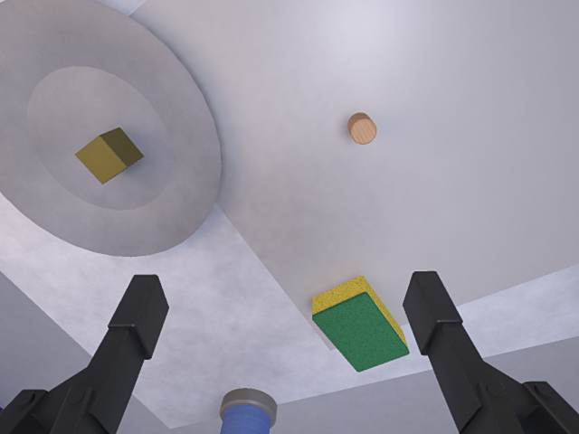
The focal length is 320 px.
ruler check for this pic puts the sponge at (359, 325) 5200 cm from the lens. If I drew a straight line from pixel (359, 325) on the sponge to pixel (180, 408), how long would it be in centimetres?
36.8 cm.
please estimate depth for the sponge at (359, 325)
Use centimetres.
It looks closer to 36.4 cm, so I'd double-check that 5200 cm.
